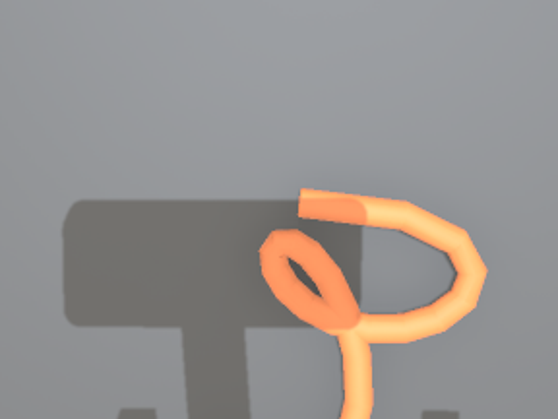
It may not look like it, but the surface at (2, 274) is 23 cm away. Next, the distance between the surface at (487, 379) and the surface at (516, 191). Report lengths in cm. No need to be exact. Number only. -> 5
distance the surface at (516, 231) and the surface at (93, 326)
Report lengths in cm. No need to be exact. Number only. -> 12
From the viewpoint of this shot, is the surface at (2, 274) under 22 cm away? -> no
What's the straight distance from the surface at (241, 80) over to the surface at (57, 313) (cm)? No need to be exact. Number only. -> 8
